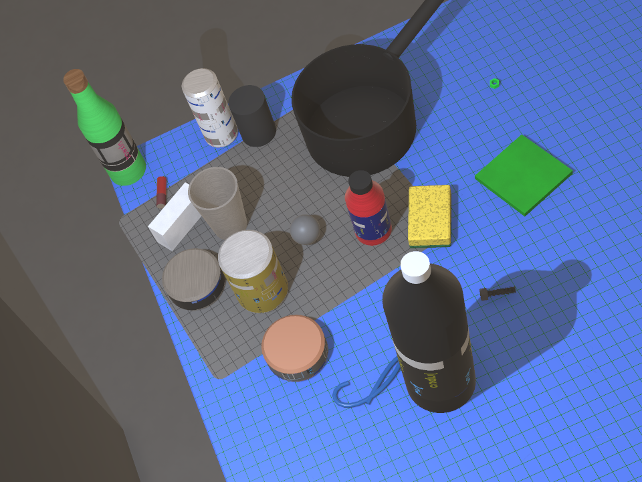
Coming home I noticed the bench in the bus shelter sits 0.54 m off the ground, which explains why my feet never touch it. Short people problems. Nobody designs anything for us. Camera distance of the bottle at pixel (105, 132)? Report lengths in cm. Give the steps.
Actual span ≈ 5.8 cm
Edges: (85, 136), (119, 116)
Apparent span = √((119 − 85)² + (136 − 116)²) = 39 px
Focal length ≈ 1090 px
Depth = focal length × actual span ÷ apparent span = 1090 × 5.8 ÷ 39 = 162.1 cm
